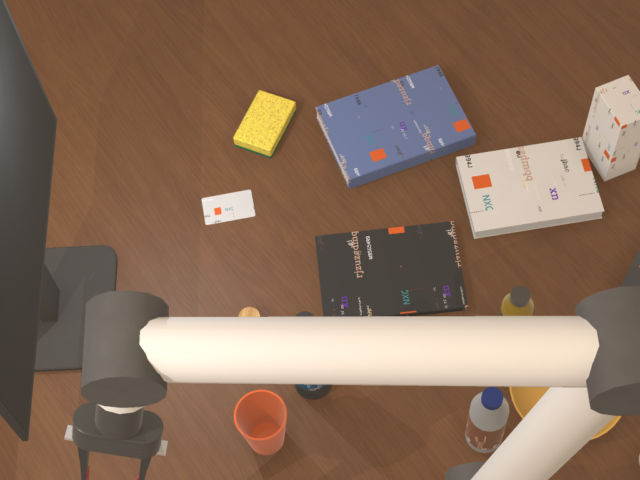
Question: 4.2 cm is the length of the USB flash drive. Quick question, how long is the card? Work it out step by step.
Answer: Distance from the camera ≈ 200.1 cm
Endpoints: (203, 211), (253, 202)
Apparent size = sqrt((253 - 203)^2 + (211 - 202)^2) = 51 px
Focal length ≈ 1180 px
Actual size = distance from the camera * apparent size / focal length = 200.1 * 51 / 1180 = 8.6 cm
